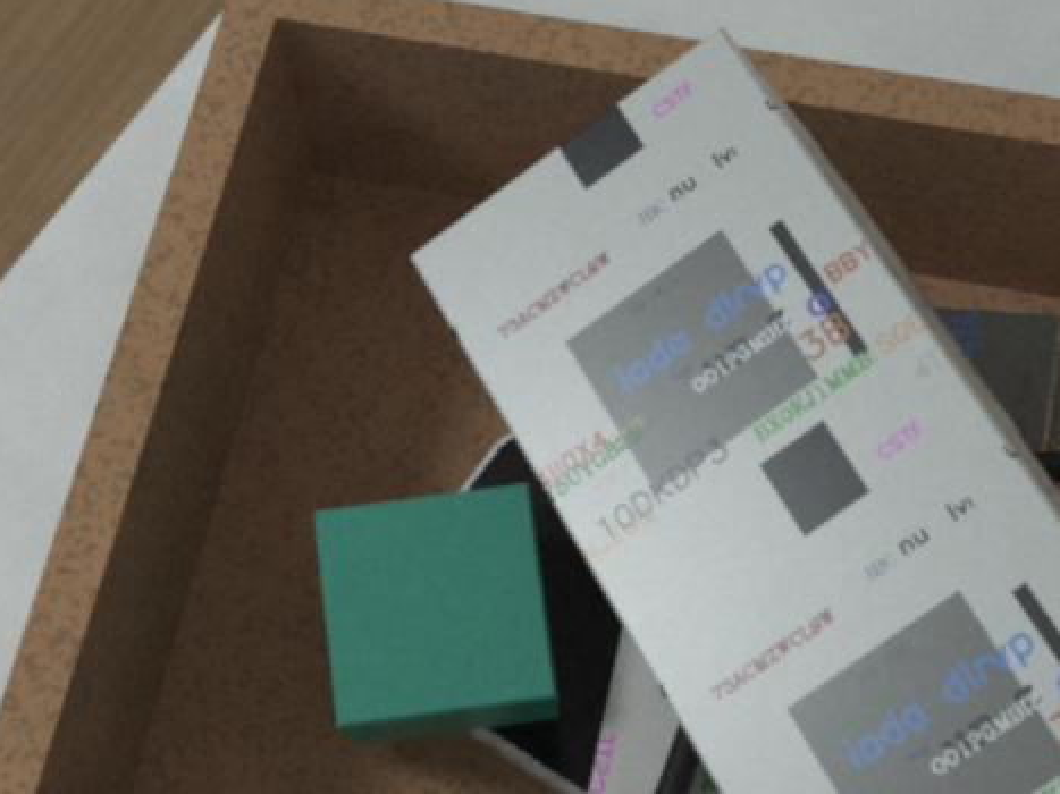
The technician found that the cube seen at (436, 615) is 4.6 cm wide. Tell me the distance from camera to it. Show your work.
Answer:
Real span = 4.6 cm, as given
Endpoints: (326, 629), (542, 600)
Span in the image = √((542 − 326)² + (629 − 600)²) = 218 px
Focal length ≈ 2500 px
Distance = focal length × real span / span in the image = 2500 × 4.6 / 218 = 52.8 cm
